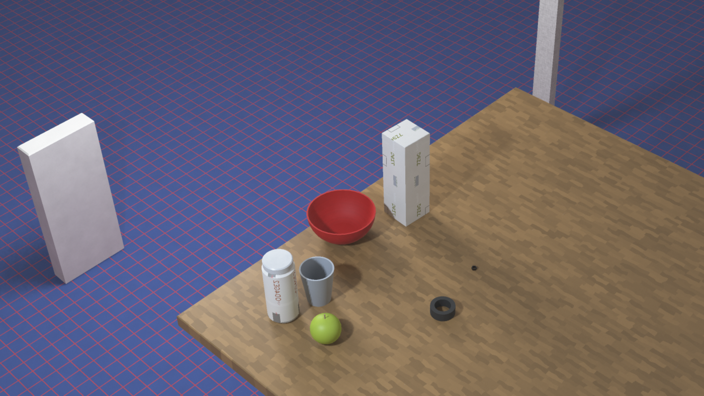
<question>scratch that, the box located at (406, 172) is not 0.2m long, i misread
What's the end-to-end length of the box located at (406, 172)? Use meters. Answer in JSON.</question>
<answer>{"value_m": 0.23}</answer>
